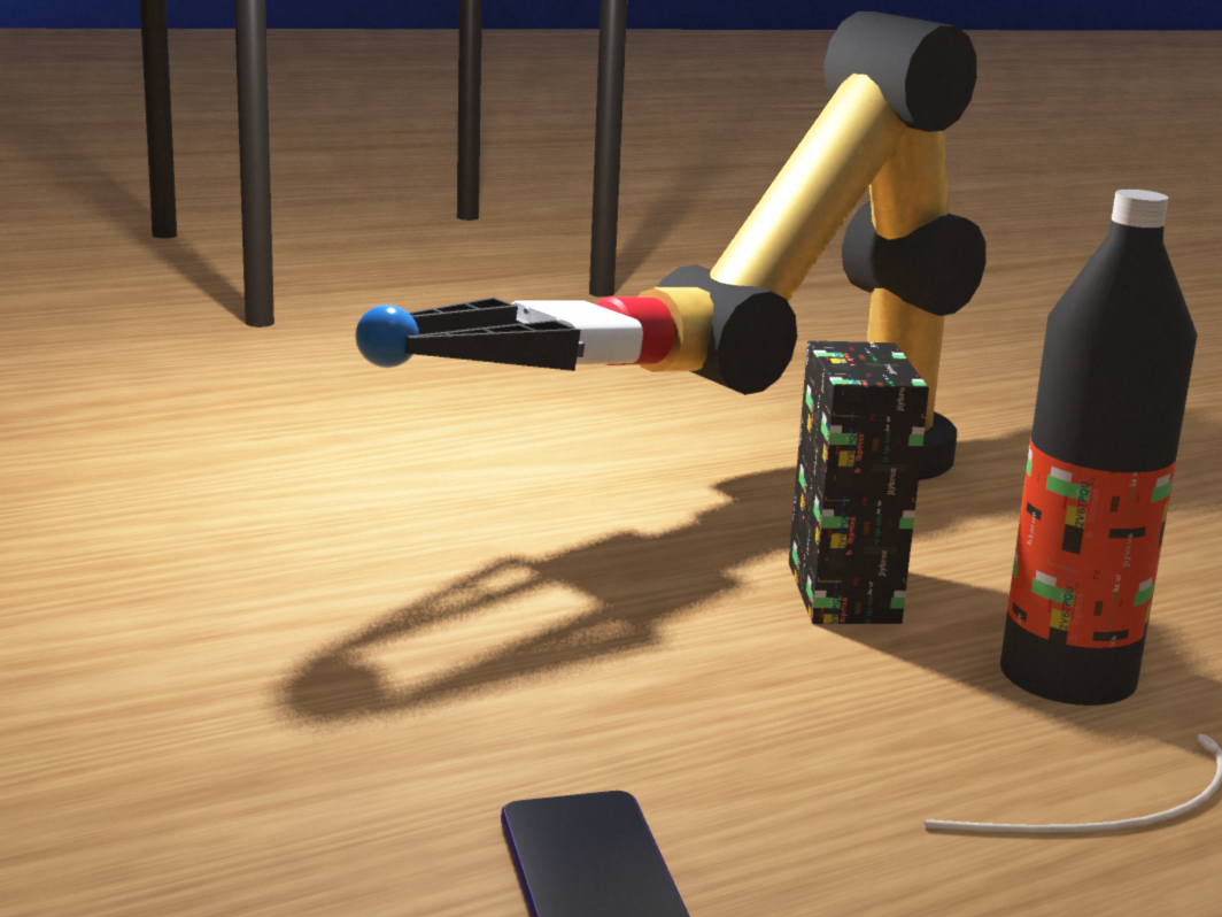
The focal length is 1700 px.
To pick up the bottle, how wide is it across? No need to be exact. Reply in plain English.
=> I'd say 9 centimetres.
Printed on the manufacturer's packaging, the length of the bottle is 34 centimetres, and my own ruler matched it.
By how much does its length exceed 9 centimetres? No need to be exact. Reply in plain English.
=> That comes to 25 centimetres.
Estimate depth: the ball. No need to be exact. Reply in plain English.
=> The camera is 114 centimetres from the ball.
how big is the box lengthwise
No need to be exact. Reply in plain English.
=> 20 centimetres end to end.
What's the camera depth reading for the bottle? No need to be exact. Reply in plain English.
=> The depth is 108 centimetres.
